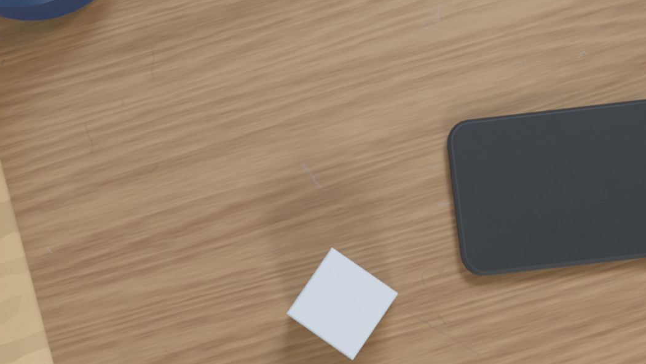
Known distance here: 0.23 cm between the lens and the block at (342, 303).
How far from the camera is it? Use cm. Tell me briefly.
That 0.23 cm doesn't fit this picture. I'd estimate 52.2 cm.
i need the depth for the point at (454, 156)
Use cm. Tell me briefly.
I'd say 55.2 cm.
